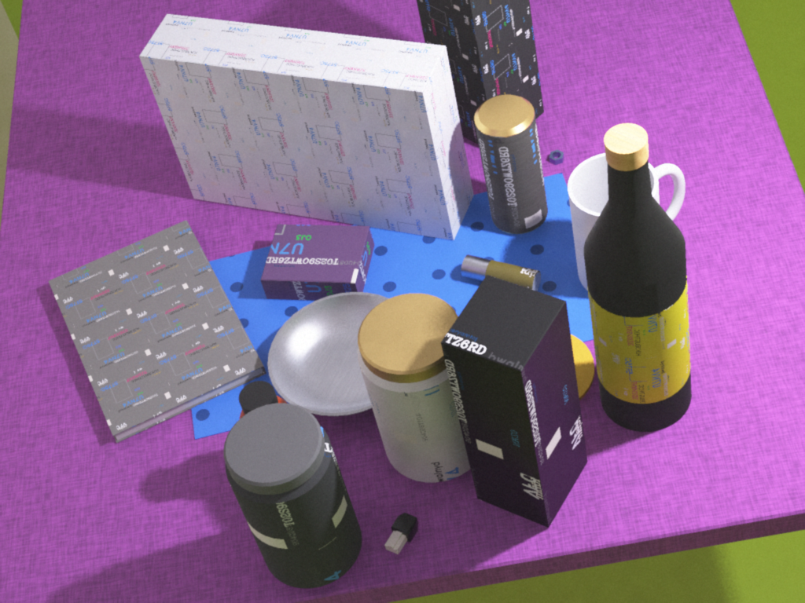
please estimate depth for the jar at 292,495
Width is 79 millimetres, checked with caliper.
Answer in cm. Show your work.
Real span ≈ 7.9 cm (your figure)
Opposite edges: (243, 513), (342, 478)
Span in pixels = √((342 − 243)² + (513 − 478)²) = 105 px
Focal length ≈ 1550 px
Distance = focal length × real span ÷ span in pixels = 1550 × 7.9 ÷ 105 = 116.6 cm
